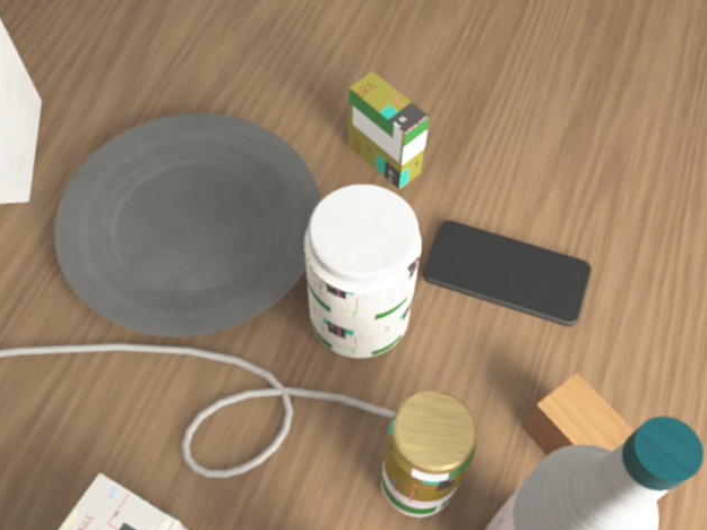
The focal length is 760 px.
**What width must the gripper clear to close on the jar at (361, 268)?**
About 83 millimeters.

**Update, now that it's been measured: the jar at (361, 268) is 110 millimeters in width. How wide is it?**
110 millimeters.

